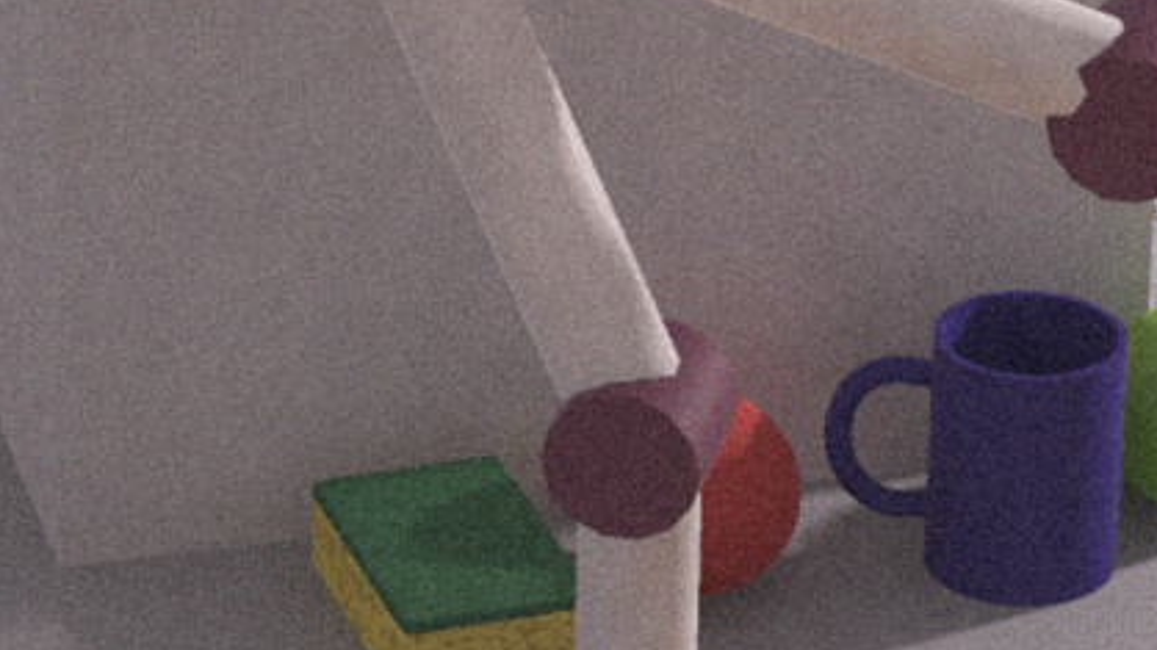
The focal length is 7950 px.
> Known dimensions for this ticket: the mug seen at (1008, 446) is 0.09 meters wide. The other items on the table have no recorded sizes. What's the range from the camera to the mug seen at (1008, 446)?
2.38 meters
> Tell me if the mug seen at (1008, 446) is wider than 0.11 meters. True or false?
False
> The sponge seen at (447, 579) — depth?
2.35 meters
